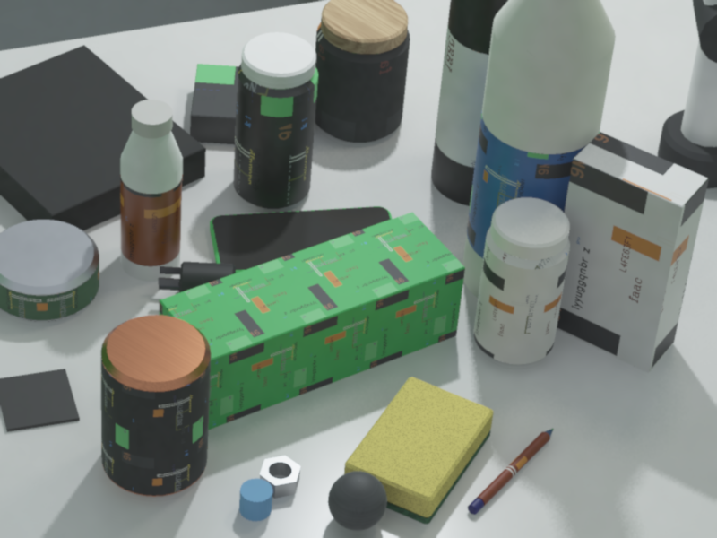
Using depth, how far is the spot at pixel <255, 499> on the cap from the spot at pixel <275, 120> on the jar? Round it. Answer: It's about 1ft.
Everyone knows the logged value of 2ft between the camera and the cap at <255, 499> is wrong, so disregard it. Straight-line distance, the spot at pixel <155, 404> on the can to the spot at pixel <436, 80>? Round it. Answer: I get 2ft.
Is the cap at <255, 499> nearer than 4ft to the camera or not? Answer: No
